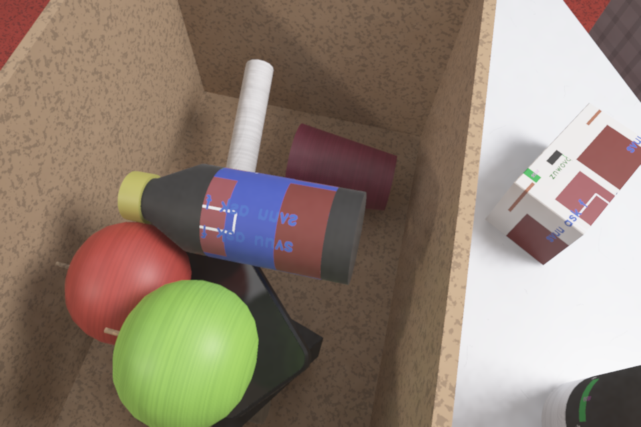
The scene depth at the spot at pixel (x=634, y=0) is 67.2 centimetres.
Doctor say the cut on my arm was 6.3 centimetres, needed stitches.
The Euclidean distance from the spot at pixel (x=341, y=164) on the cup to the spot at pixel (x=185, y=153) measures 18.1 centimetres.
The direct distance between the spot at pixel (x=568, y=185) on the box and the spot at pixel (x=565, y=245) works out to 5.2 centimetres.
